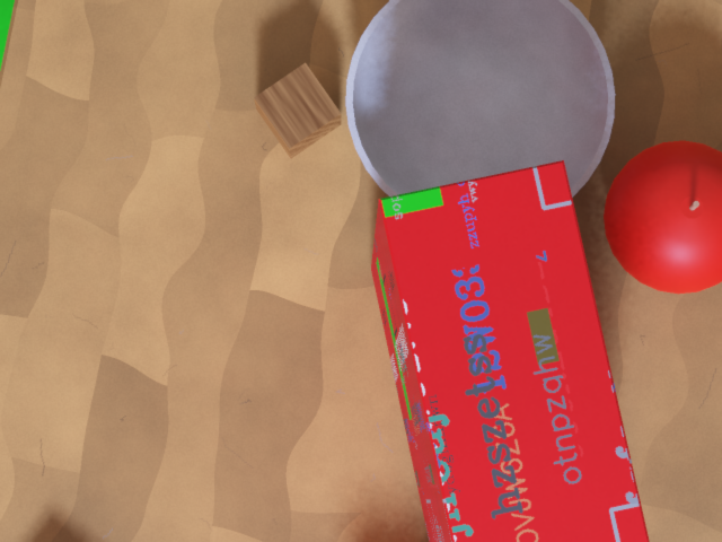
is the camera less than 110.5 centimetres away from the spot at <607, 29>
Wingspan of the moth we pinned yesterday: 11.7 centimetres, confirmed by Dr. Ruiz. yes
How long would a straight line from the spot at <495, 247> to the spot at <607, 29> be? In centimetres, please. 25.7
